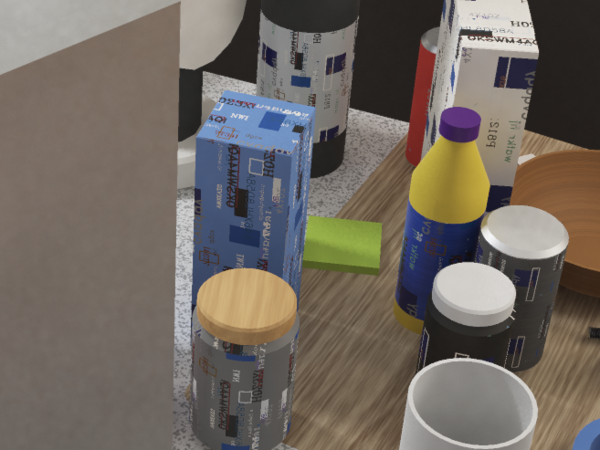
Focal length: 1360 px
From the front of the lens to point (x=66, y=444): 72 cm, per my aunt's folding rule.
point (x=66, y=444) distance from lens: 72 cm
